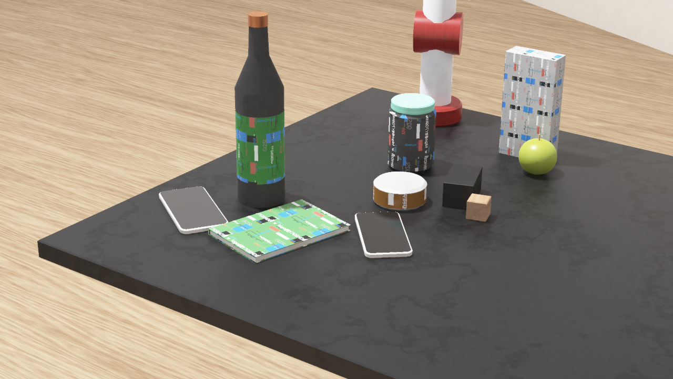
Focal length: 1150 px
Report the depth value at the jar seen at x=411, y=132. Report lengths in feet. 6.3 feet
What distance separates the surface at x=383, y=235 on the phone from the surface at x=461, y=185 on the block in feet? 0.6 feet
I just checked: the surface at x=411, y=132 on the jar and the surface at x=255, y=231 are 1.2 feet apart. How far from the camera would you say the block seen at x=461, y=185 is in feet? 6.1 feet
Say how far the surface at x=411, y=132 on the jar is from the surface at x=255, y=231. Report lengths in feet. 1.2 feet
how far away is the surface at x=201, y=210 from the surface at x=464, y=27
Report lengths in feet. 12.3 feet
